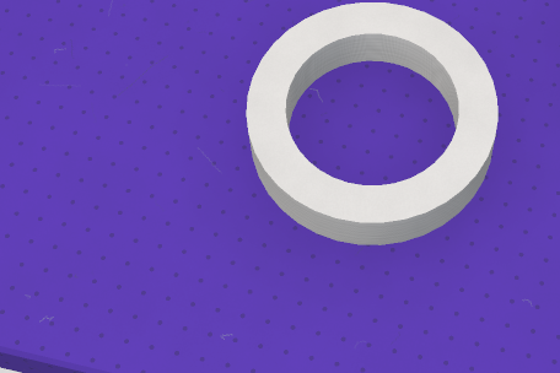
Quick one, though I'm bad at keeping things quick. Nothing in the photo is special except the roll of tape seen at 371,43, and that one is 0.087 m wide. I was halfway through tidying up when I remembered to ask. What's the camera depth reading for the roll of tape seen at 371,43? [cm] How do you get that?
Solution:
Actual size = 8.7 cm (from the question)
Edges: (248, 102), (492, 143)
Size in the image = √((492 - 248)² + (143 - 102)²) = 247 px
Focal length ≈ 1270 px
Distance = focal length × actual size / size in the image = 1270 × 8.7 / 247 = 44.7 cm
